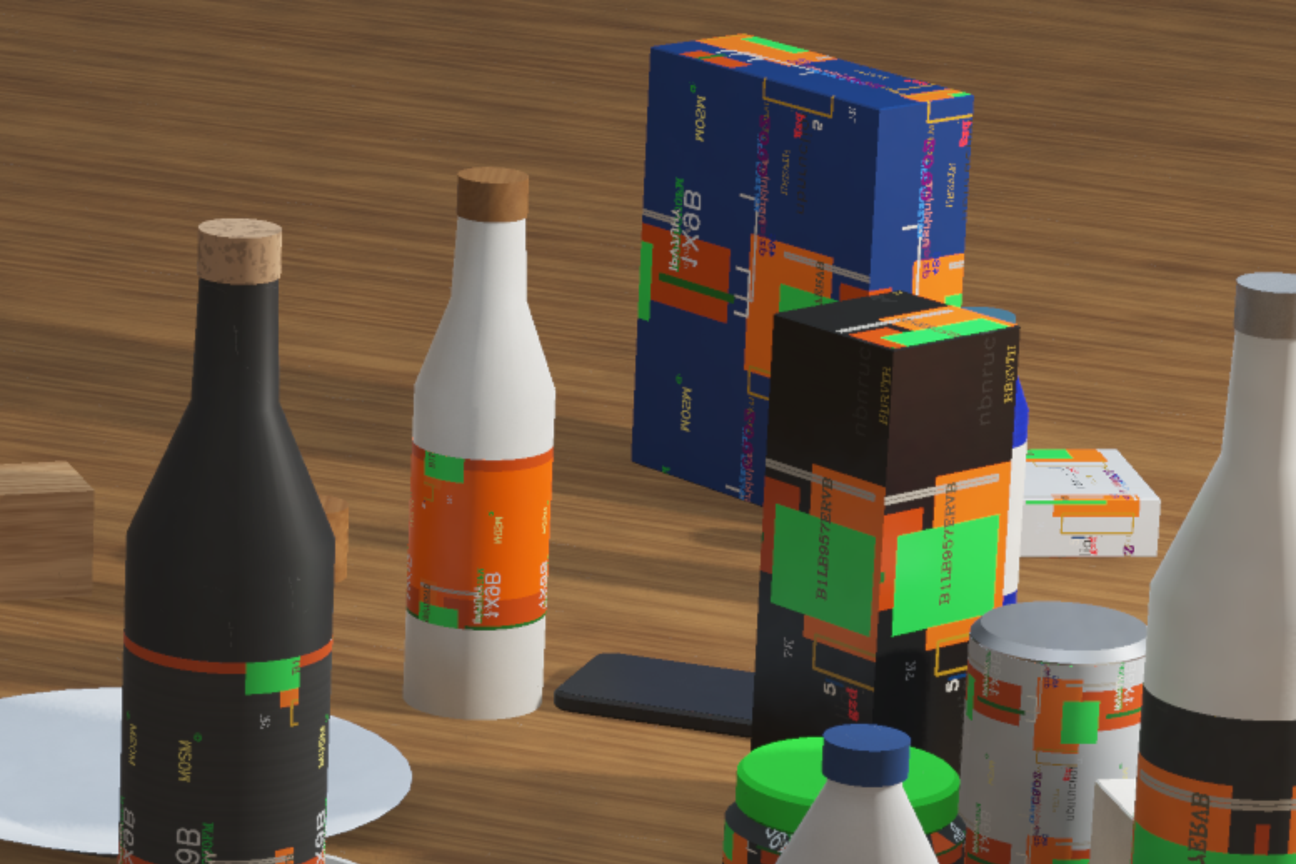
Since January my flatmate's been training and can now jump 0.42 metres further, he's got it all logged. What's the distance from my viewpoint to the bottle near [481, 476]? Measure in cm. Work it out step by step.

Actual size ≈ 23.6 cm
Edge pixels: (471, 719), (494, 168)
Apparent size = sqrt((494 - 471)^2 + (719 - 168)^2) = 551 px
Focal length ≈ 6470 px
Depth = focal length * actual size / apparent size = 6470 * 23.6 / 551 = 277.1 cm
